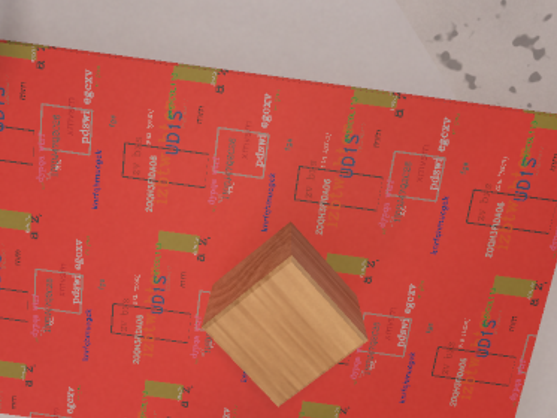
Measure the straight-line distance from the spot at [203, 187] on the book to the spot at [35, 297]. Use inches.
3 inches
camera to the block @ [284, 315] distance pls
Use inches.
8 inches
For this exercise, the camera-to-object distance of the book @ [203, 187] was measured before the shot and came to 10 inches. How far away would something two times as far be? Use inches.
20 inches
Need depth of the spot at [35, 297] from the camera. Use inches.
11 inches
